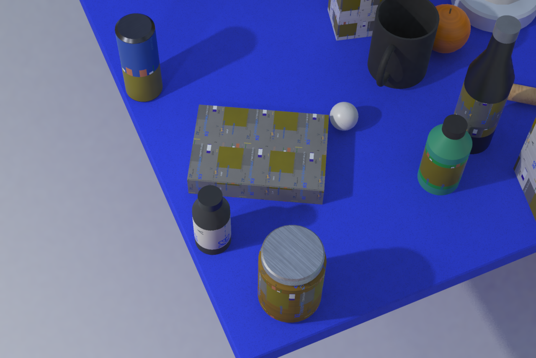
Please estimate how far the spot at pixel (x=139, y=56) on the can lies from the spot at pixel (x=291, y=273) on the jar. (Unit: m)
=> 0.381 m
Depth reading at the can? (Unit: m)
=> 1.221 m
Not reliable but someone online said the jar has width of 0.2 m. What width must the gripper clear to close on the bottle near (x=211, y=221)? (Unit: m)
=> 0.046 m
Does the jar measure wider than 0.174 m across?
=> no
